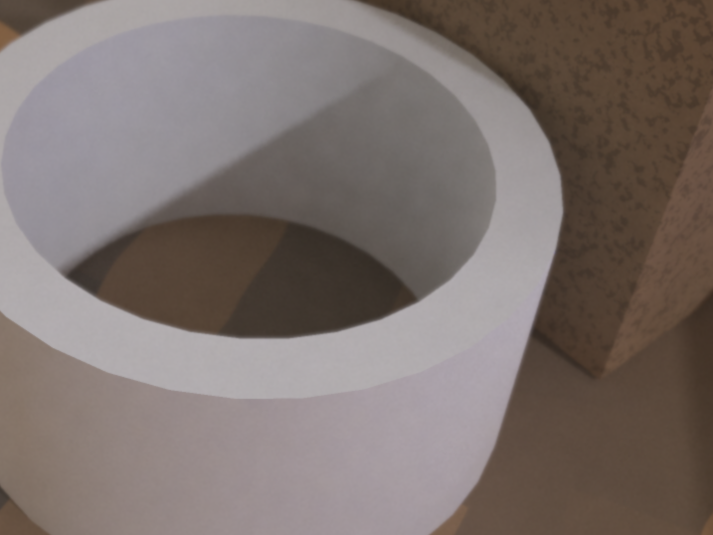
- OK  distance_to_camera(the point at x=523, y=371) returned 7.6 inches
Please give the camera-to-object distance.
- 7.6 inches
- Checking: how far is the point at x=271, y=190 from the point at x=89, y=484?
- about 2.8 inches
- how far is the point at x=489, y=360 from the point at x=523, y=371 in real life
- about 1.8 inches
